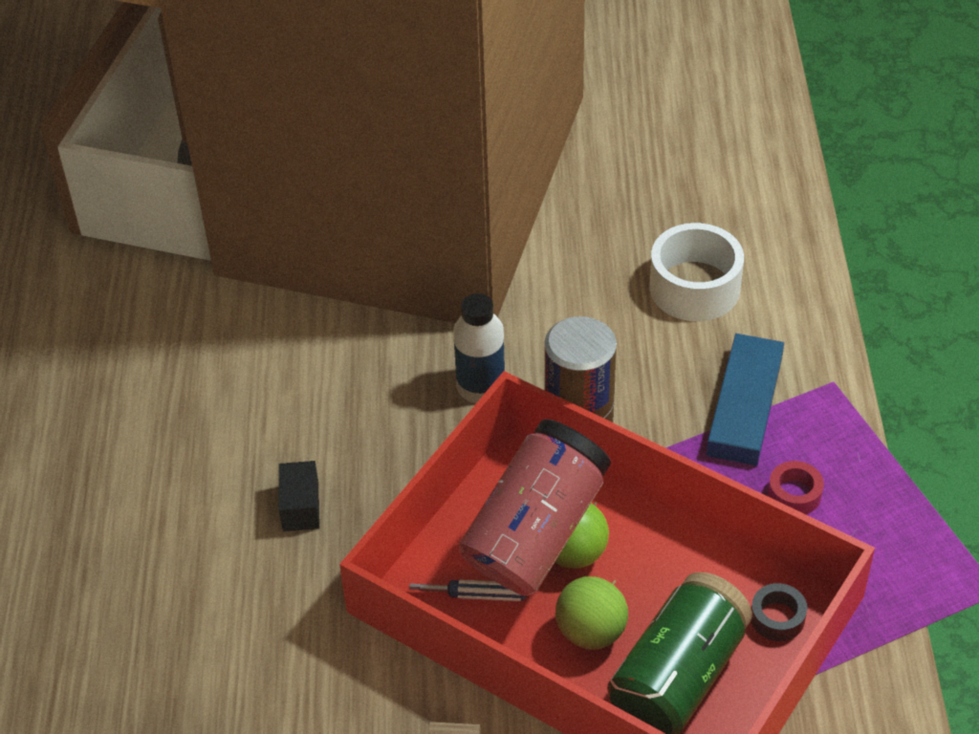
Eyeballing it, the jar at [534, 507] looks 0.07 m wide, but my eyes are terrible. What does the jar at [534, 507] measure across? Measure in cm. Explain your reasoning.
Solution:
Distance ≈ 156.7 cm
Edge pixels: (498, 482), (574, 530)
Size in the image = √((574 - 498)² + (530 - 482)²) = 90 px
Focal length ≈ 1840 px
Actual size = distance × size in the image / focal length = 156.7 × 90 / 1840 = 7.7 cm
